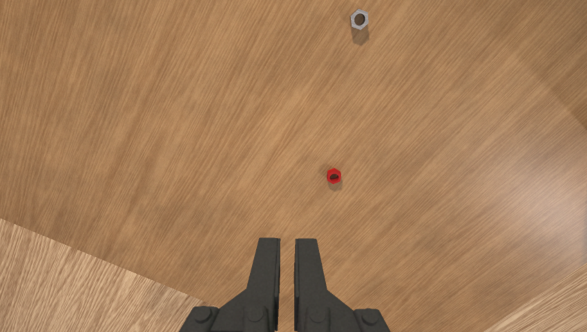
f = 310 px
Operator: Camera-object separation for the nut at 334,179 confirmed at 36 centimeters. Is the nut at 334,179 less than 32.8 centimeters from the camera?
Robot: nope
